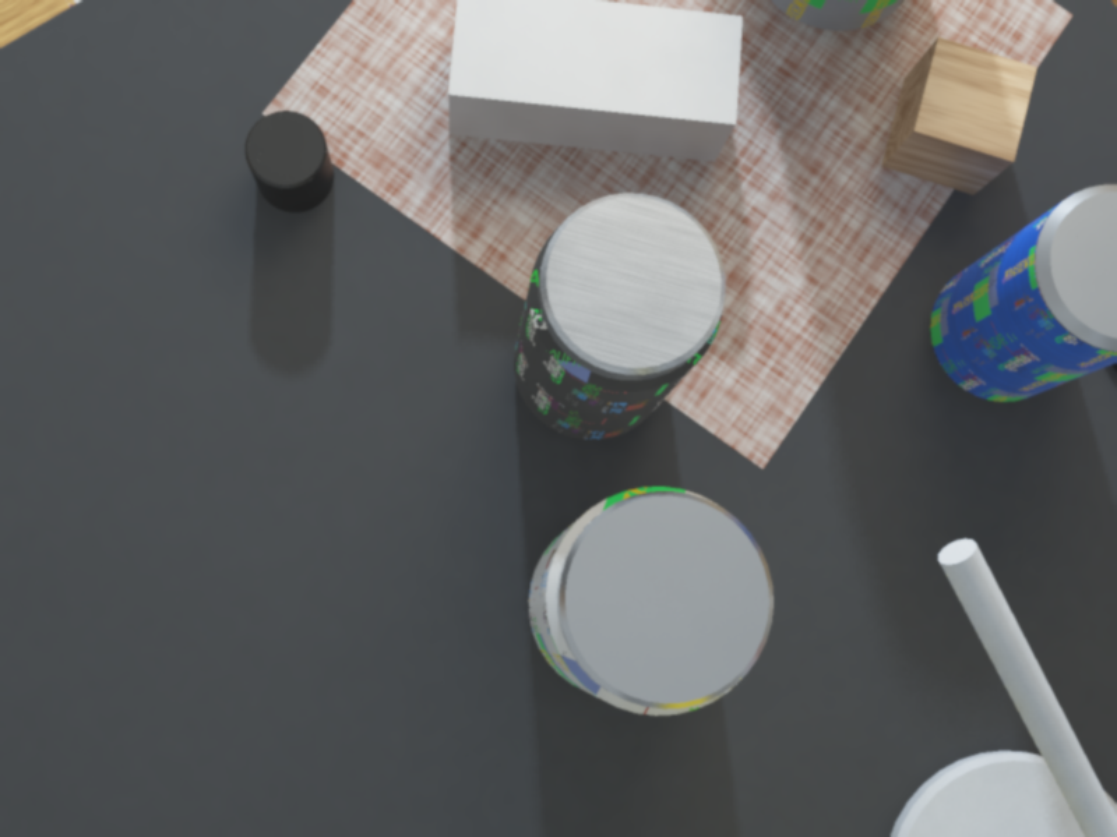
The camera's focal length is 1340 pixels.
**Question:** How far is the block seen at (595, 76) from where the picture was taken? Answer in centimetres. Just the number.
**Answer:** 58

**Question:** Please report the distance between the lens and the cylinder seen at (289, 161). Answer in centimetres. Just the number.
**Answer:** 57.4

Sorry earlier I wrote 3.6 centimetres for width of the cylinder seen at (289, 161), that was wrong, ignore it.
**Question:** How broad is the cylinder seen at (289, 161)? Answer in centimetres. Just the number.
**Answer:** 3.3

